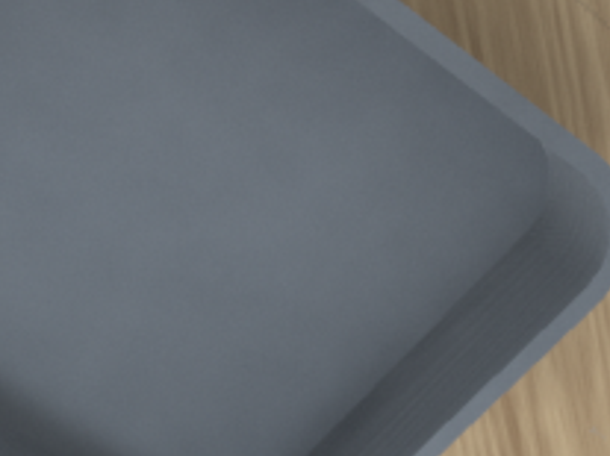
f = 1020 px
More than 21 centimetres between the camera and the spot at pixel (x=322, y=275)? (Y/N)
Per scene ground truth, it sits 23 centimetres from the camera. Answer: Y
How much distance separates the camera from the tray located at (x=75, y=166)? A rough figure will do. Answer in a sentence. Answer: The range from the camera to the tray located at (x=75, y=166) is 21 centimetres.
